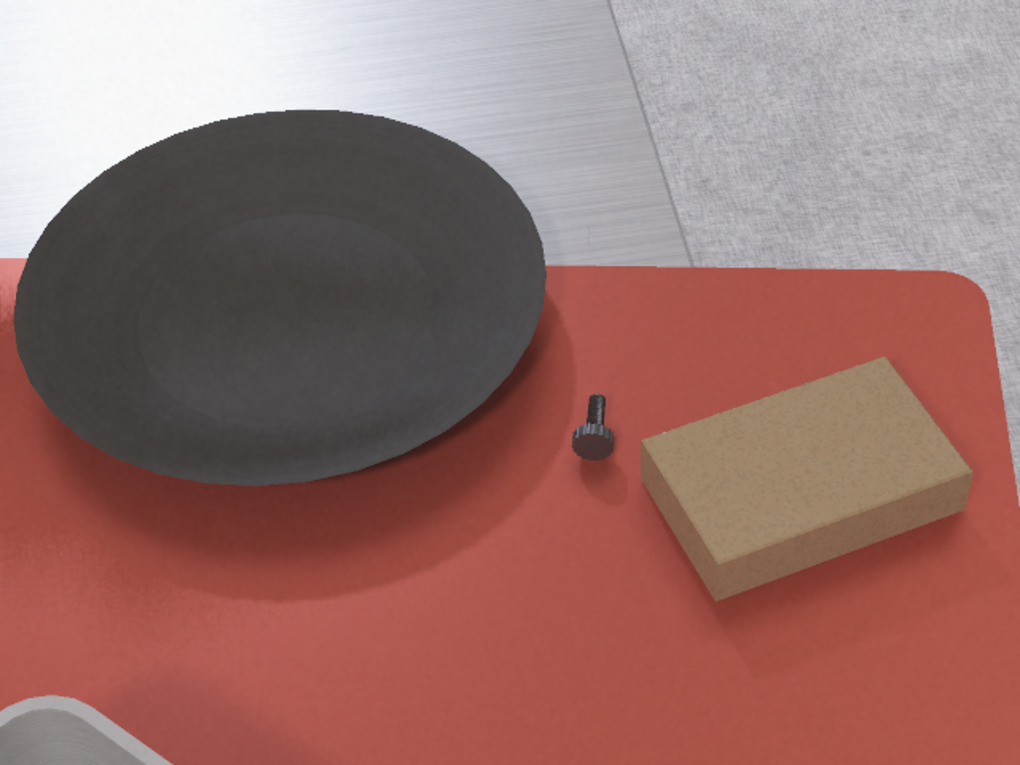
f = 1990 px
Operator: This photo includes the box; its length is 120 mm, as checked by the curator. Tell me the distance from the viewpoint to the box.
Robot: It's 822 mm away.
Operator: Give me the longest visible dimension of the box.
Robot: It's 120 mm long.
